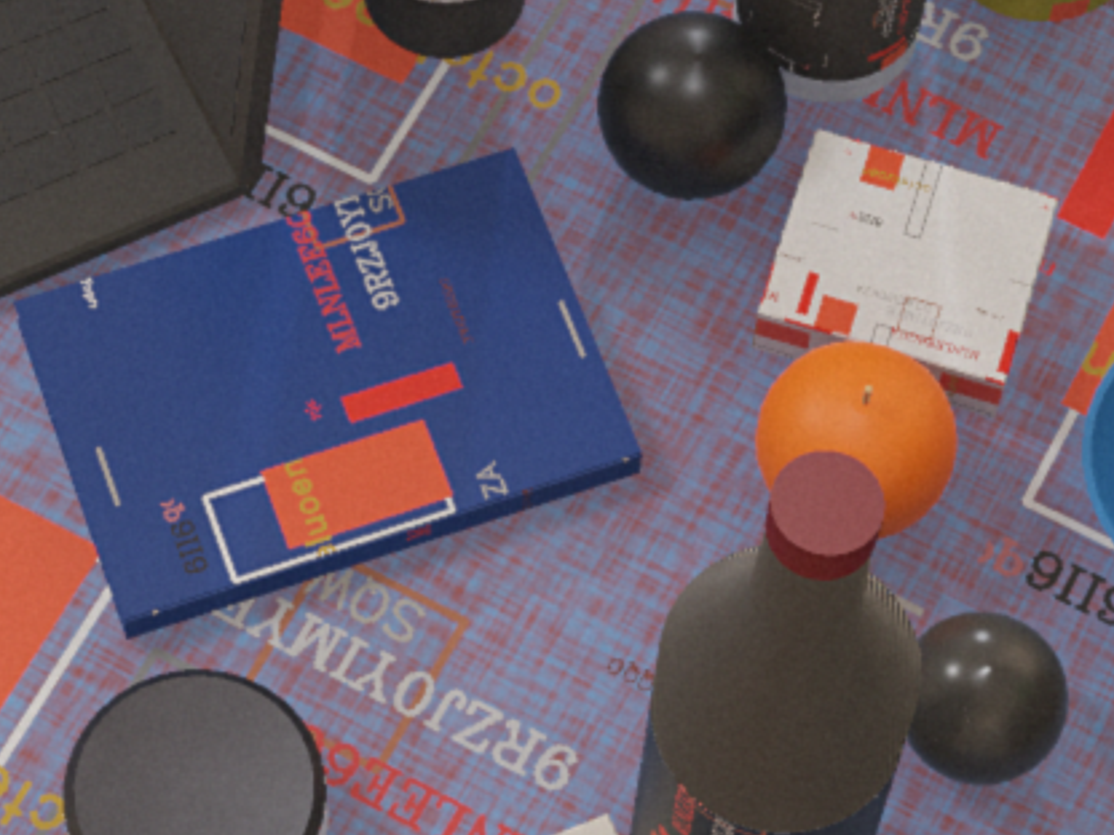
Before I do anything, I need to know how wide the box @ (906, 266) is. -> around 0.086 m
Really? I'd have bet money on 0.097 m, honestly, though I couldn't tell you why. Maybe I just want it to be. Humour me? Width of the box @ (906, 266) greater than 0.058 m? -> yes
